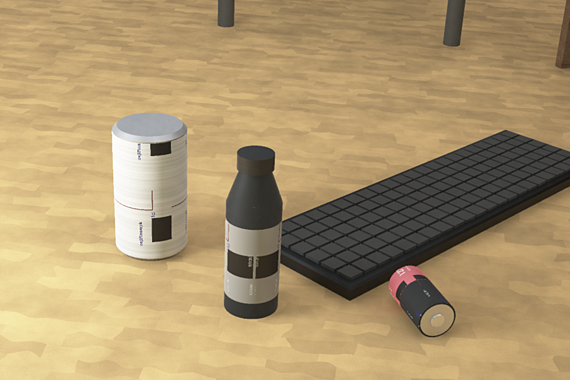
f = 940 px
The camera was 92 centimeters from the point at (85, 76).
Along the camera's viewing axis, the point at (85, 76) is 92 centimeters out.
